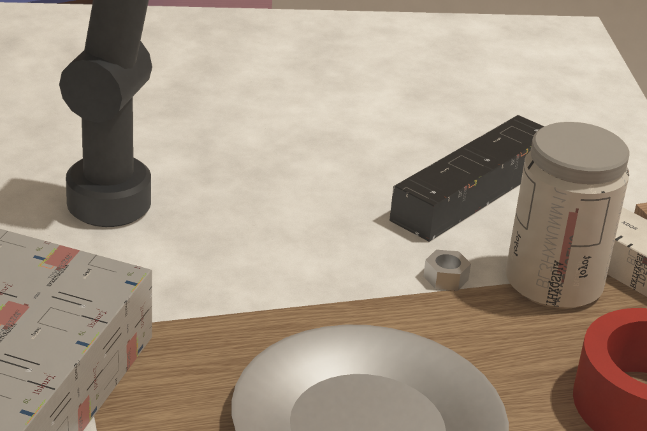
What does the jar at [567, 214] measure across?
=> ~78 millimetres
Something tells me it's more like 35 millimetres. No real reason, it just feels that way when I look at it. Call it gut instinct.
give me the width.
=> ~78 millimetres
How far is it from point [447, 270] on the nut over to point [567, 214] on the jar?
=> ~113 millimetres
